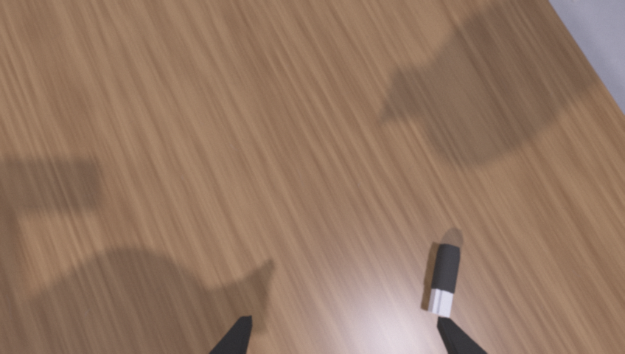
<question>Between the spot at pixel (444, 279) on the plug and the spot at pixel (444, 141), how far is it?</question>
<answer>10.2 cm.</answer>
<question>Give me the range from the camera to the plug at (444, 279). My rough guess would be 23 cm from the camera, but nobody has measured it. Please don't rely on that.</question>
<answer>24.7 cm.</answer>
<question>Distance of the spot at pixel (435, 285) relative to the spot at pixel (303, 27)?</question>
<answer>20.9 cm.</answer>
